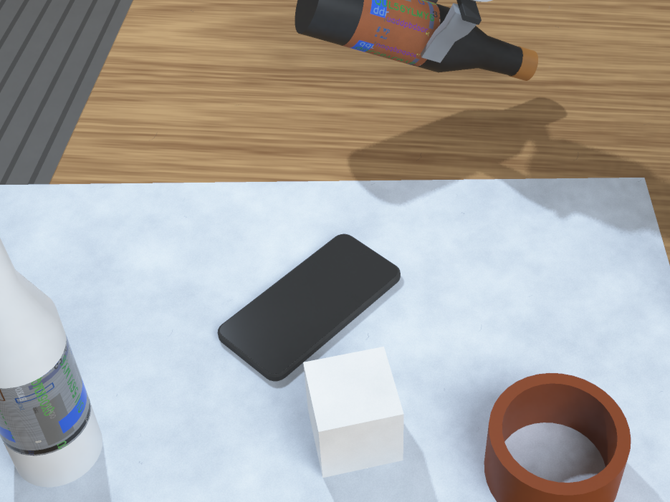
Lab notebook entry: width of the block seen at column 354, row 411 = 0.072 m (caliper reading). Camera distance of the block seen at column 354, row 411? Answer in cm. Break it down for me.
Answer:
True span ≈ 7.2 cm, as given
Opposite edges: (310, 420), (399, 401)
Span in the image = √((399 − 310)² + (420 − 401)²) = 91 px
Focal length ≈ 1010 px
Distance from the camera = focal length × true span ÷ span in the image = 1010 × 7.2 ÷ 91 = 79.9 cm
